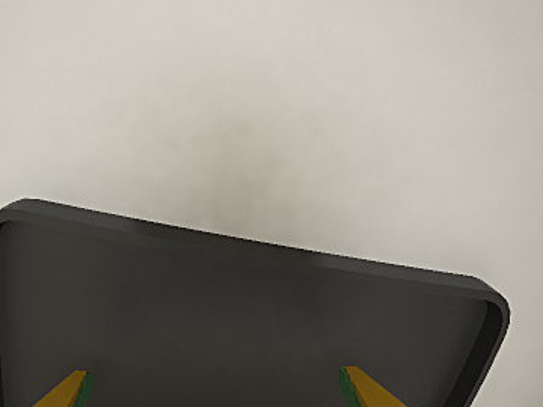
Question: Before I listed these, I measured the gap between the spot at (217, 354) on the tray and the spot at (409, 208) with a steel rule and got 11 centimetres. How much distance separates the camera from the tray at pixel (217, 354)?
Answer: The depth is 19 centimetres.

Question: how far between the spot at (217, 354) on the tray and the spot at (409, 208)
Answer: It's 11 centimetres.

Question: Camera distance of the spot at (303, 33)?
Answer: Depth: 16.4 centimetres.

